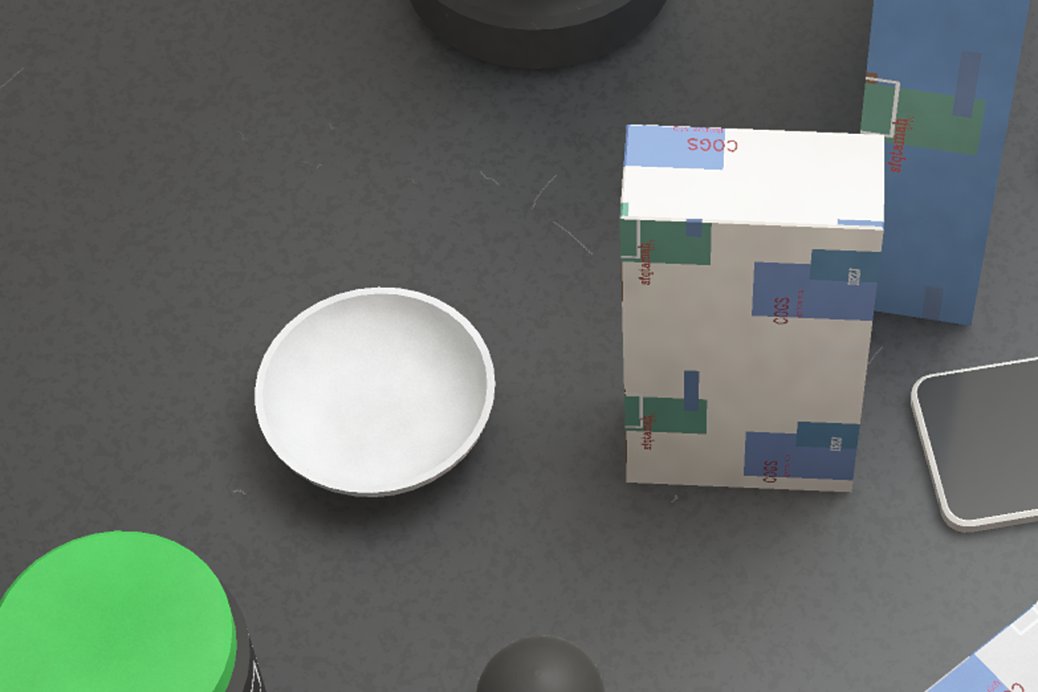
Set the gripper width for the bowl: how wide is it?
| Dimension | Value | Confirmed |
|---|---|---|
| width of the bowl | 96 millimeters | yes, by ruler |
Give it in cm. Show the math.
Physical size = 9.6 cm (as stated)
No estimate is needed, so the answer is 9.6 cm.
